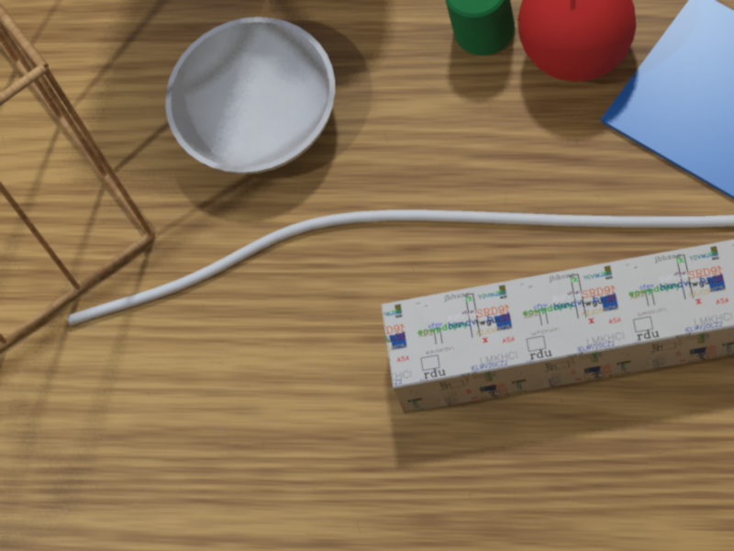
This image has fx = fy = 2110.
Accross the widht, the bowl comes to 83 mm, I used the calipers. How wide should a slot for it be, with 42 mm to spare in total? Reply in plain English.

Going by the figure you gave, it's 125 mm.

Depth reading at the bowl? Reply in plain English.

1045 mm from the camera.

